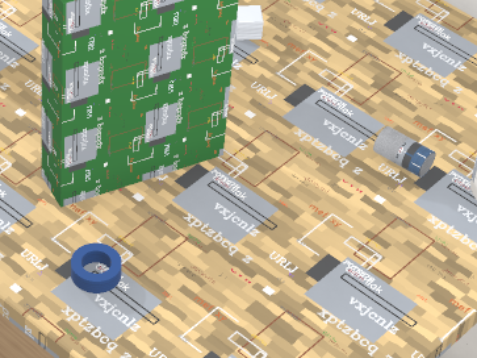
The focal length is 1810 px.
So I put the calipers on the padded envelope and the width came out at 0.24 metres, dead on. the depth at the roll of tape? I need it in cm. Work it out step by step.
Physical span ~ 5.3 cm
Edge pixels: (71, 268), (121, 268)
Span in the image = 121 - 71 = 50 px
Depth = focal length * physical span / span in the image = 1810 * 5.3 / 50 = 191.9 cm
